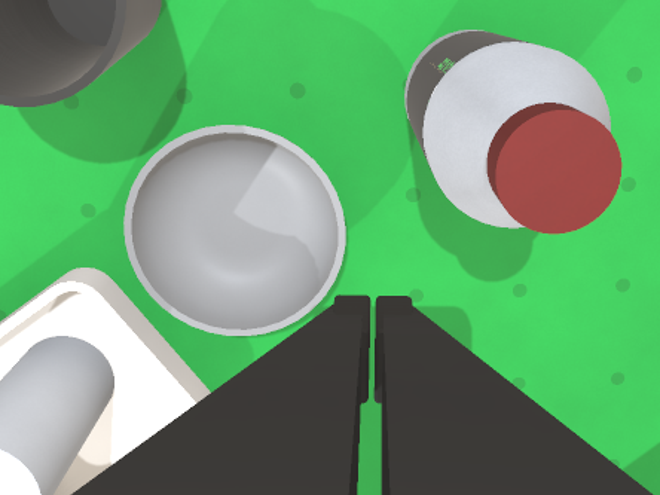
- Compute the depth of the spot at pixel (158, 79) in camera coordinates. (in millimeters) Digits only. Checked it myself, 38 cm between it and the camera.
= 380
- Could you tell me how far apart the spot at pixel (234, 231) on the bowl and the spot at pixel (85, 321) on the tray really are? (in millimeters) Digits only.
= 93
